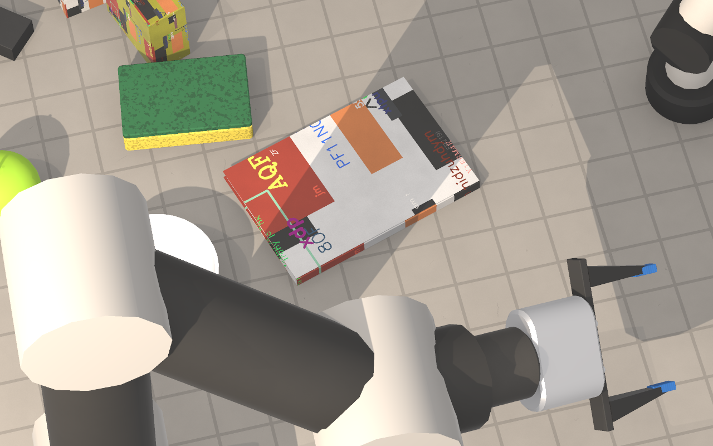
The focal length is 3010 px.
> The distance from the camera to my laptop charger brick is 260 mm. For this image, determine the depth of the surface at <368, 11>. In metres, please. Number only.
2.6
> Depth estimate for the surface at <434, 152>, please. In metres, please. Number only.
2.51
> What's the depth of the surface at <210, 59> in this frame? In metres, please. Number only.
2.54
